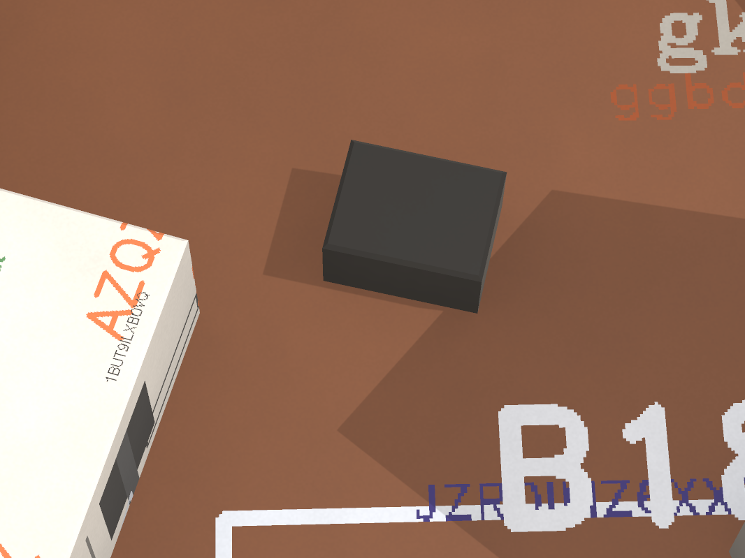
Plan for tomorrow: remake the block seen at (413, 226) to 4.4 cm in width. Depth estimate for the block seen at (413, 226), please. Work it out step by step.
True size: about 3.5 cm
Opposite edges: (332, 208), (492, 242)
Size in pixels = sqrt((492 - 332)^2 + (242 - 208)^2) = 164 px
Focal length: about 2140 px
Distance = focal length * true size / size in pixels = 2140 * 3.5 / 164 = 45.7 cm
